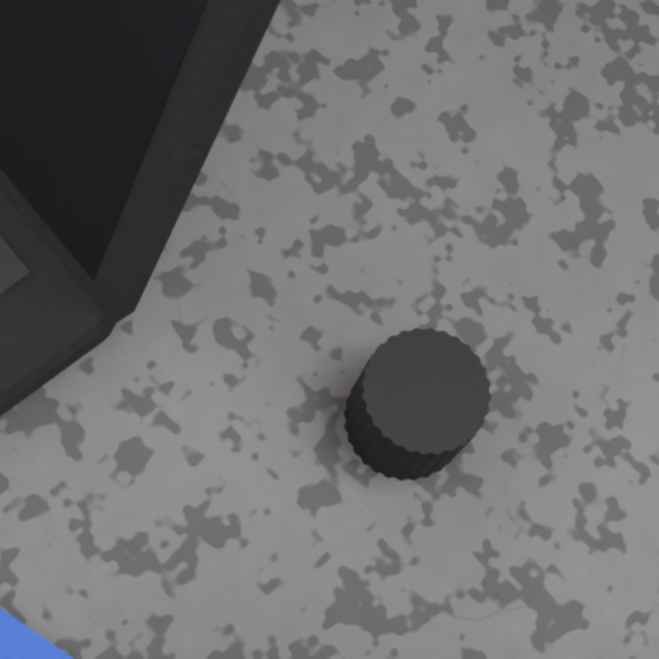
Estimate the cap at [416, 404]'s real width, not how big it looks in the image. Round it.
Somewhere near 0.03 m.

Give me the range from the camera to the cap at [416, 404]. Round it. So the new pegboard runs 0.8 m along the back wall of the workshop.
0.37 m.

